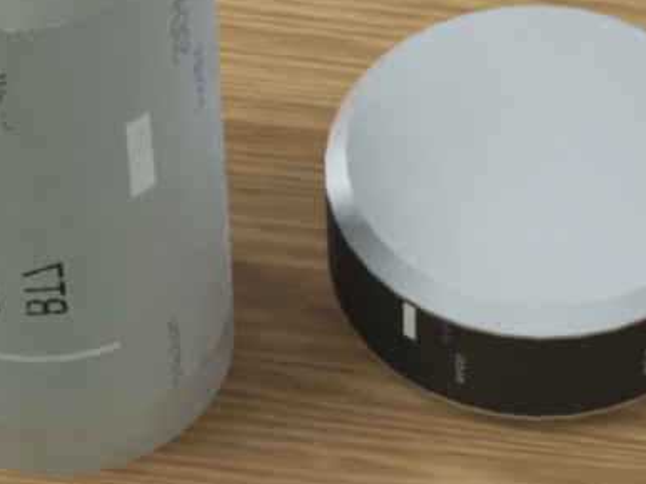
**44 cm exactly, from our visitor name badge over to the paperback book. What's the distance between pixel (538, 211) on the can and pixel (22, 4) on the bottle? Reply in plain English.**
Looks like 13.9 cm.

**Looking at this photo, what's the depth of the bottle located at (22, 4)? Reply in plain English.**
Close to 59 cm.

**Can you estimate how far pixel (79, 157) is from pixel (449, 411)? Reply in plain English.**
11.5 cm

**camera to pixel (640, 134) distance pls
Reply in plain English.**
70.1 cm from the camera.

